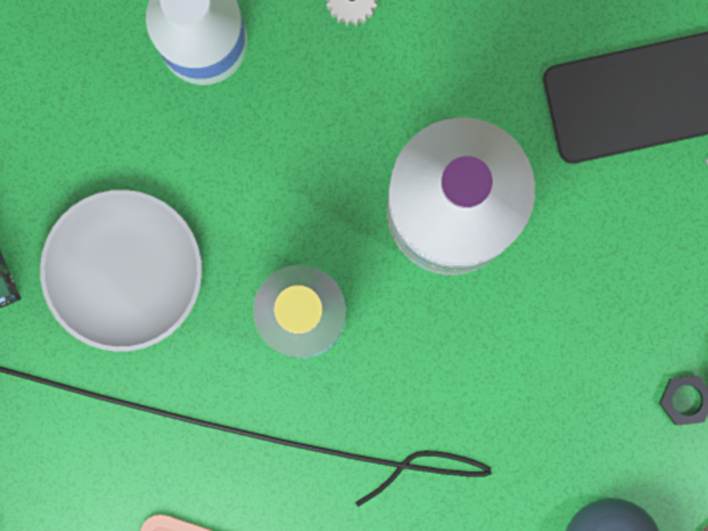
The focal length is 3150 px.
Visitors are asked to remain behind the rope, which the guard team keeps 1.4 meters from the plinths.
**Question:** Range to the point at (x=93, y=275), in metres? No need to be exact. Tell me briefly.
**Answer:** Roughly 2.1 meters.

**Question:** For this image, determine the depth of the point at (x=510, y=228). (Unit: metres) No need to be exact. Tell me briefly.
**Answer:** Depth: 1.9 meters.

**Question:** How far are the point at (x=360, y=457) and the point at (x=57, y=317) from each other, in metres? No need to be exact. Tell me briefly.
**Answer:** Just about 0.2 meters.

